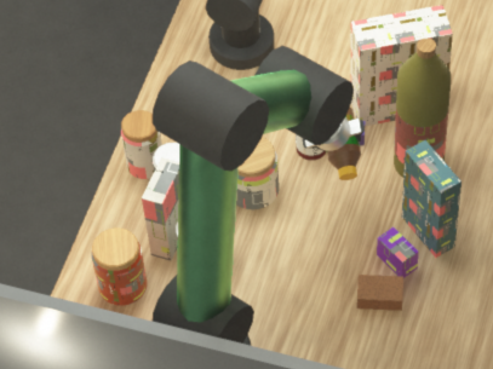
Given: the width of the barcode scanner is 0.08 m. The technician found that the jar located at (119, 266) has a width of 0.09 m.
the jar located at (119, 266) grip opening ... 0.09 m
